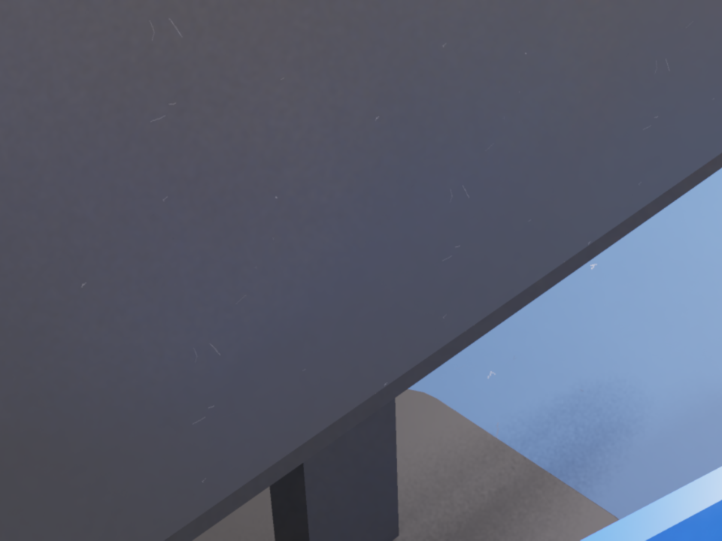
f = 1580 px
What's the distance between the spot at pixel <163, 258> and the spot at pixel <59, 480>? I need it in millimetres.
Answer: 86
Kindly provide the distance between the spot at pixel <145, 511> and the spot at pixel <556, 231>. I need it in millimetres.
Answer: 235
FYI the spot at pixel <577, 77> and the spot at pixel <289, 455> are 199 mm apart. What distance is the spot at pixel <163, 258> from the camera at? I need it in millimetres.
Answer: 533
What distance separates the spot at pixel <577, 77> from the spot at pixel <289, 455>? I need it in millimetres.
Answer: 199
